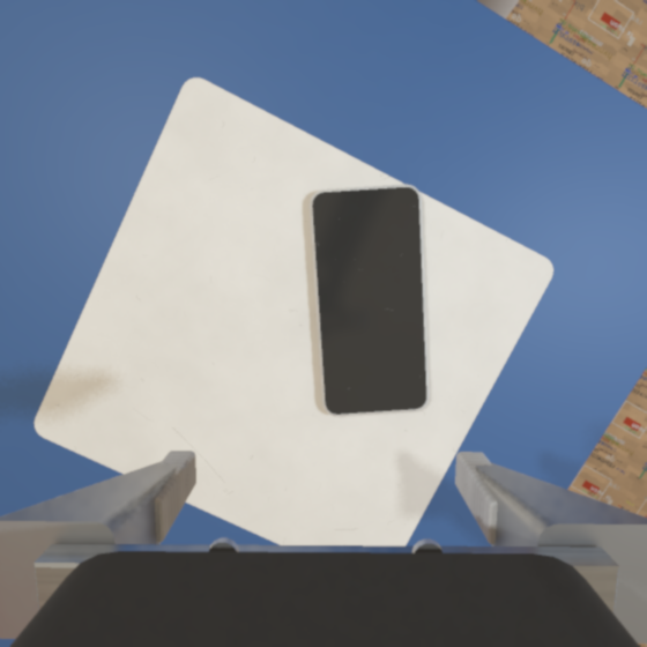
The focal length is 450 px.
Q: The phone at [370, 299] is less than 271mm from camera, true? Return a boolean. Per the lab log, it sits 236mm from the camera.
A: true
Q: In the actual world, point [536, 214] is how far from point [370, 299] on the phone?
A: about 100mm
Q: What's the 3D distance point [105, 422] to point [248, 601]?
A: about 232mm
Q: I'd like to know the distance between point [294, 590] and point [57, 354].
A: about 242mm
